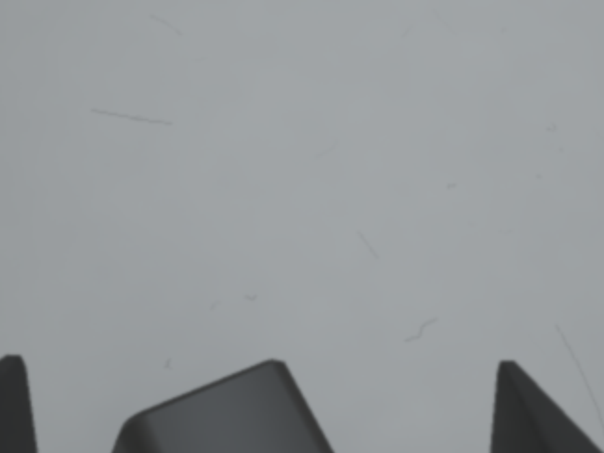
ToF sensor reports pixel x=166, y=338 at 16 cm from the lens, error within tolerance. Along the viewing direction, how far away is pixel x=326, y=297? 17.7 cm
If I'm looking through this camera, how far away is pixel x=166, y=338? 16 cm
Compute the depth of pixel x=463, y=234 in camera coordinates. 20 cm
